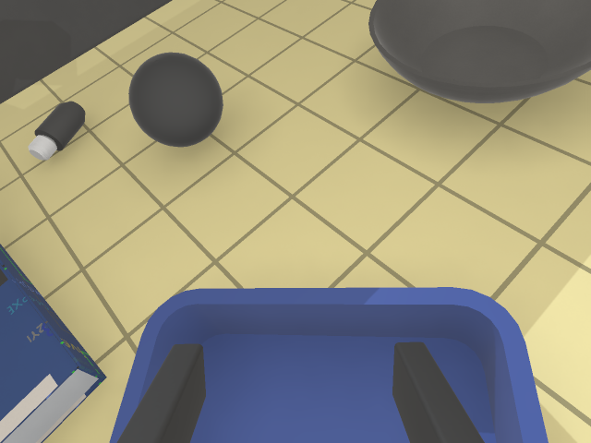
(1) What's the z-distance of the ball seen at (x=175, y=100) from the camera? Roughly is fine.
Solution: roughly 9 inches
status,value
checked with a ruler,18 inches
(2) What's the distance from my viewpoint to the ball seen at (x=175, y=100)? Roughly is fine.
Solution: 18 inches
